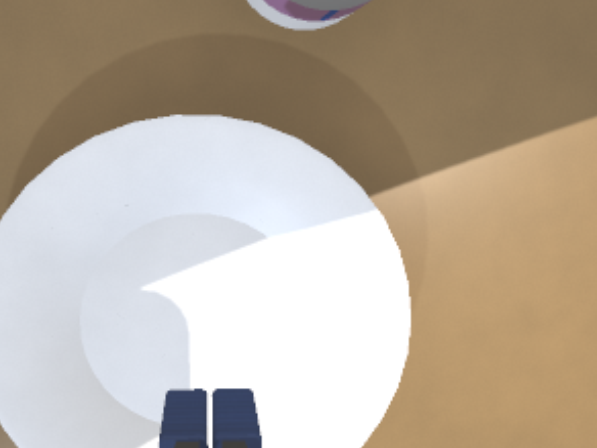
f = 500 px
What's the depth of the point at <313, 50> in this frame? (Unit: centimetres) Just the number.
17.6
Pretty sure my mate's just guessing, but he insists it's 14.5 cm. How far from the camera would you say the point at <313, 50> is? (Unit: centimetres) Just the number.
17.6
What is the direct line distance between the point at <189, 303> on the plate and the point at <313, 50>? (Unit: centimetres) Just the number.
9.9
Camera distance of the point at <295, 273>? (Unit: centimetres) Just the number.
18.6
